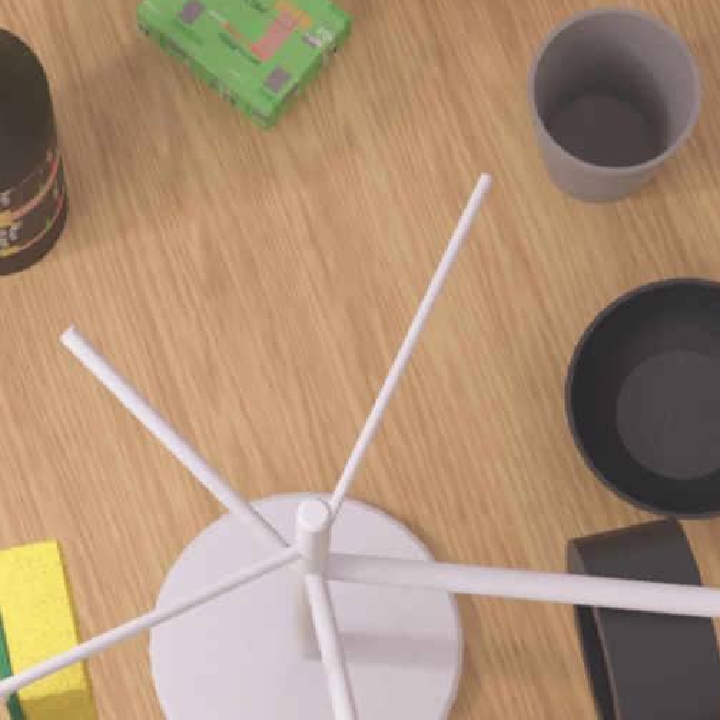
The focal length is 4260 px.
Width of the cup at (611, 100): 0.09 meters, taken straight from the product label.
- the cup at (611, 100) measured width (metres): 0.09
